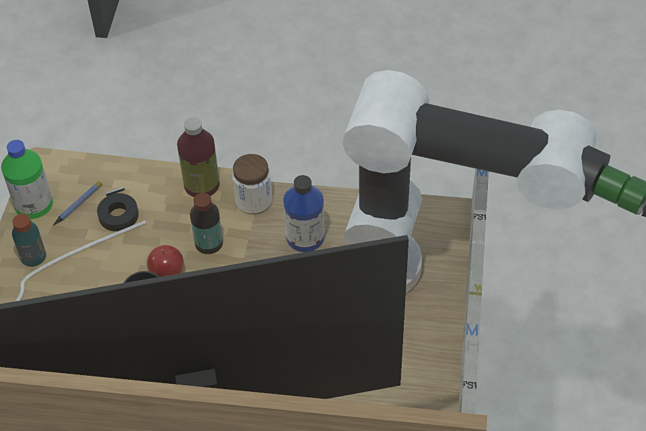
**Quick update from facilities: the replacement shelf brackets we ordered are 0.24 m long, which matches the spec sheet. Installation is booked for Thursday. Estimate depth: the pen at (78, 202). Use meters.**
2.3

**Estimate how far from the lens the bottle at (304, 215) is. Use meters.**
2.15

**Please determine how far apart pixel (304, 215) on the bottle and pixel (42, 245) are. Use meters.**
0.46

